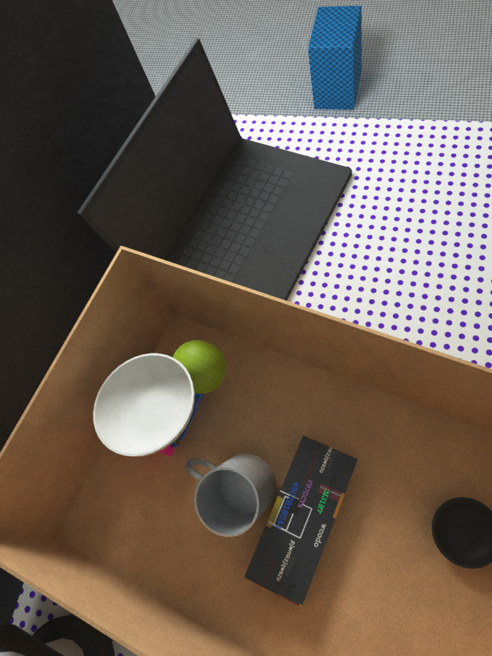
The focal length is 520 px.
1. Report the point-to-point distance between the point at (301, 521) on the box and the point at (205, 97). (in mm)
687 mm
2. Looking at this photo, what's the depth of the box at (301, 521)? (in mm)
693 mm
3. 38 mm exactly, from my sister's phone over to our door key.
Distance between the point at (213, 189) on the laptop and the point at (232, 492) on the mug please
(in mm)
542 mm
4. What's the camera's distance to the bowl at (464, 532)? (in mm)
682 mm
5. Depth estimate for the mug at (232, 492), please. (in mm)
752 mm
